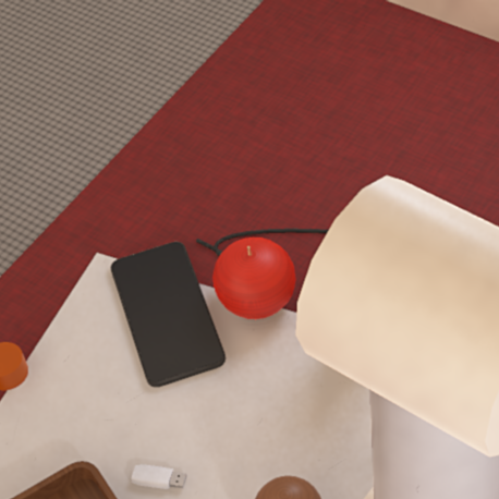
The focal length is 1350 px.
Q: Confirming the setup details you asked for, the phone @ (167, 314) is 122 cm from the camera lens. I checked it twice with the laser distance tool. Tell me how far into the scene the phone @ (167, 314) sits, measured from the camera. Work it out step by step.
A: Depth ≈ 122.0 cm (as stated)
No estimate is needed, so the answer is 122.0 cm.
